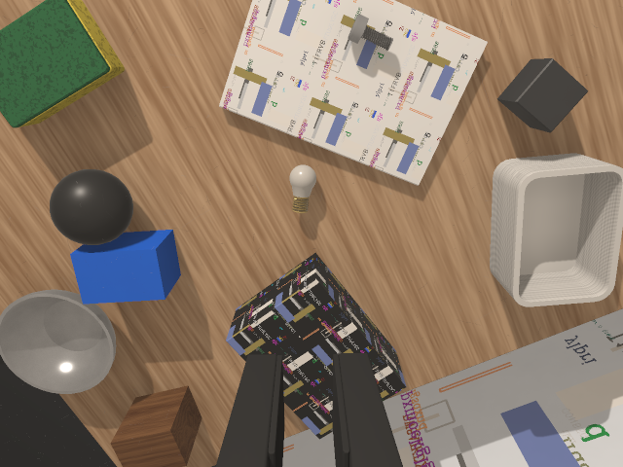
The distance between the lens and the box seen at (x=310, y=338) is 388mm.
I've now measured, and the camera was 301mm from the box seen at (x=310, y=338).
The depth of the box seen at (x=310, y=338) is 301mm.
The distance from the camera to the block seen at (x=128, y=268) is 293mm.
